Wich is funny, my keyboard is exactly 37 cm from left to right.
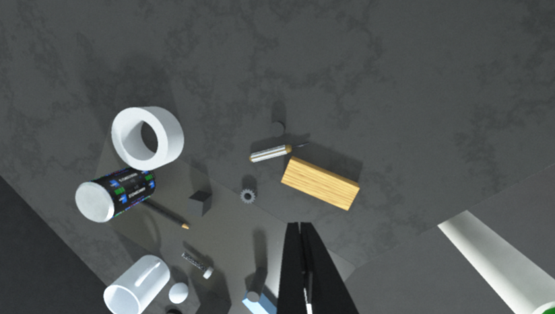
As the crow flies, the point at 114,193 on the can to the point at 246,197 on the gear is 22 cm.
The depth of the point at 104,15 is 41 cm.
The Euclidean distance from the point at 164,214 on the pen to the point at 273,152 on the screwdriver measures 28 cm.
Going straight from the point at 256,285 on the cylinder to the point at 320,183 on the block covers 23 cm.
